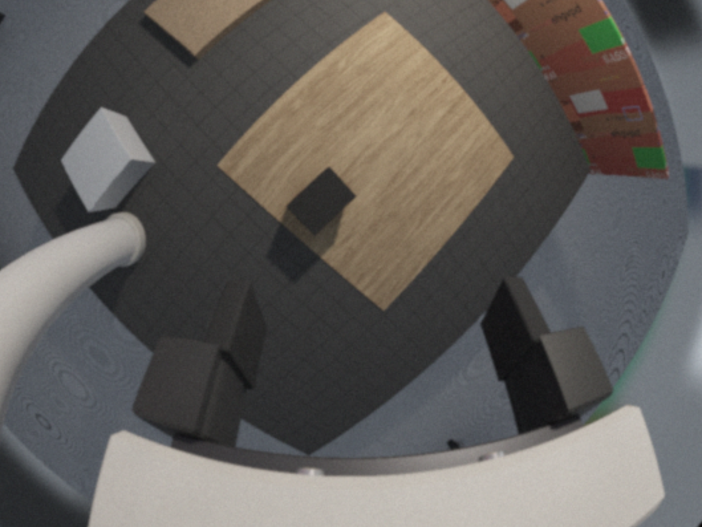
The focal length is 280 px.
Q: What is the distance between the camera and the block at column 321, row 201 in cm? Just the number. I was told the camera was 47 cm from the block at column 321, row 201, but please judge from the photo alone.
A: 35.6
